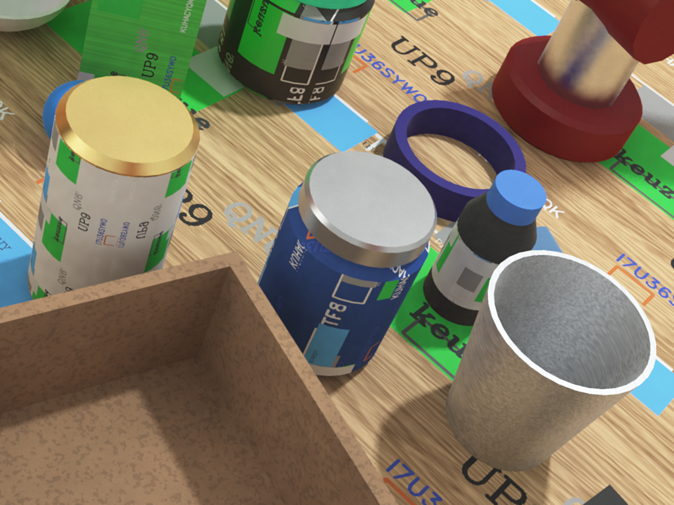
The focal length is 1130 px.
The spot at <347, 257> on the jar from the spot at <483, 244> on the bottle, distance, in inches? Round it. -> 4 inches
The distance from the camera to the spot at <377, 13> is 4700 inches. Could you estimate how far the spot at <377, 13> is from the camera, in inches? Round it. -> I think there's been a mix-up: it looks like 34 inches, not 4700 inches.
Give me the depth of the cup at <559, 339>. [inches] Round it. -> 24 inches
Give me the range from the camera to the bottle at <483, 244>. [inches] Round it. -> 24 inches
